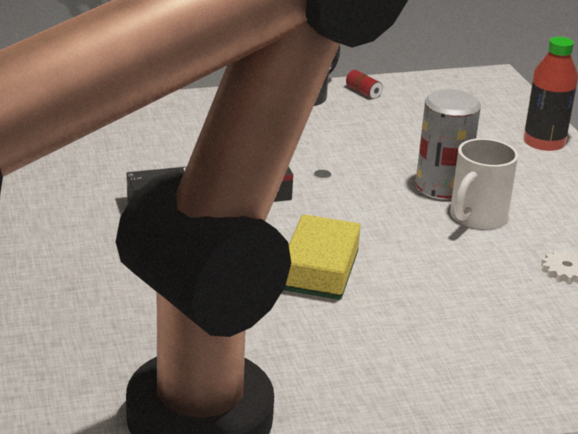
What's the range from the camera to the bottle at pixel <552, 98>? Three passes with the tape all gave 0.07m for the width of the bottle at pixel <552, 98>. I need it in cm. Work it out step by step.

Actual span ≈ 7.0 cm (from the question)
Edge pixels: (531, 89), (573, 97)
Span in pixels = √((573 - 531)² + (97 - 89)²) = 43 px
Focal length ≈ 1250 px
Depth = focal length · actual span / span in pixels = 1250 · 7.0 / 43 = 203.5 cm
